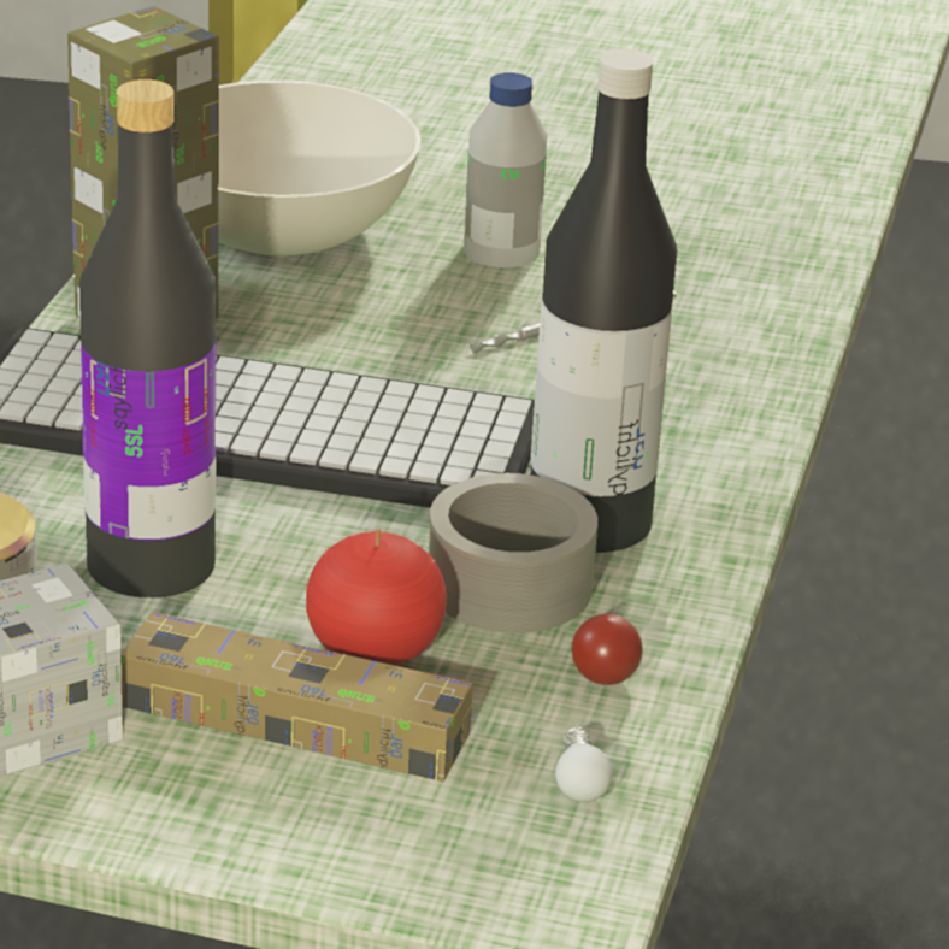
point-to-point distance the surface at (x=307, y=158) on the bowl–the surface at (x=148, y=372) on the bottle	0.57 m
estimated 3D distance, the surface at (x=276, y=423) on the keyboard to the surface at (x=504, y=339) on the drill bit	0.2 m
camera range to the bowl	2.14 m
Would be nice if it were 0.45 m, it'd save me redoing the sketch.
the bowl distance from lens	2.14 m
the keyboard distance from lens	1.82 m
